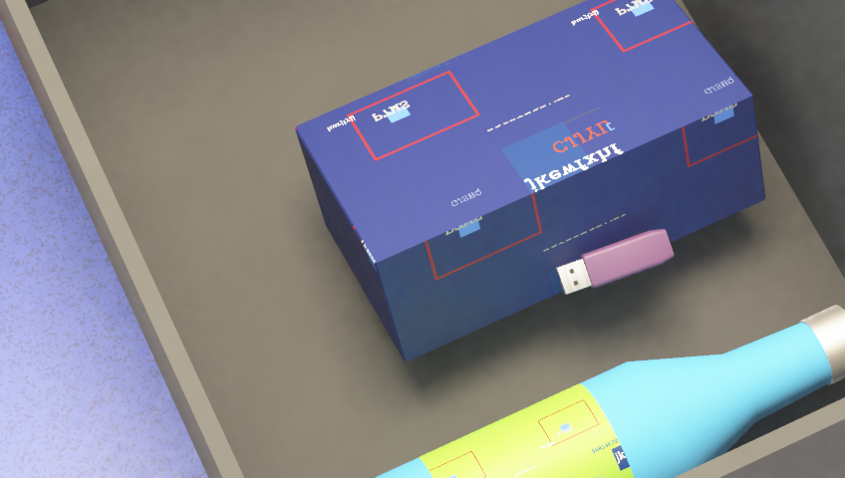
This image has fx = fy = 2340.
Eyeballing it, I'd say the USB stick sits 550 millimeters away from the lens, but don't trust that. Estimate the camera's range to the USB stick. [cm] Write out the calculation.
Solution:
Actual size: about 1.5 cm
Edges: (608, 245), (620, 277)
Size in the image = sqrt((620 - 608)^2 + (277 - 245)^2) = 34 px
Distance from the camera = focal length * actual size / size in the image = 2340 * 1.5 / 34 = 103.2 cm
